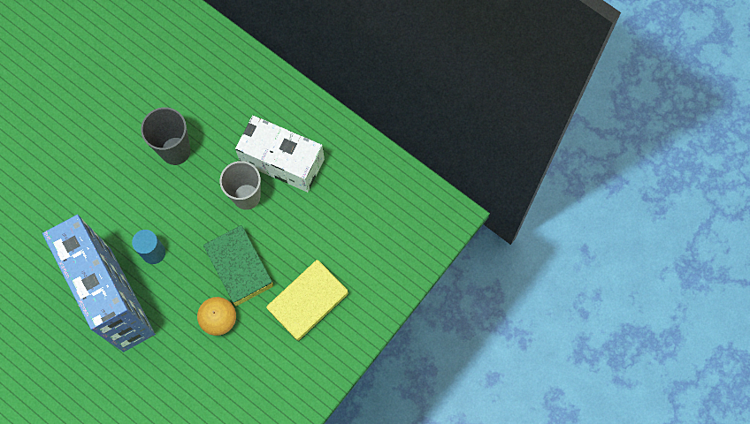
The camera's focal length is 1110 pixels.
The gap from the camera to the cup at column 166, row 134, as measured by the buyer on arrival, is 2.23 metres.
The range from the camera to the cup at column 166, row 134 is 2.23 metres.
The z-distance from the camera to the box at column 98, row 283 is 1.92 metres.
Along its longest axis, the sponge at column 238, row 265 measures 0.13 metres.
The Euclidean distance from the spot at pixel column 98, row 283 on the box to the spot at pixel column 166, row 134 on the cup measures 0.42 metres.
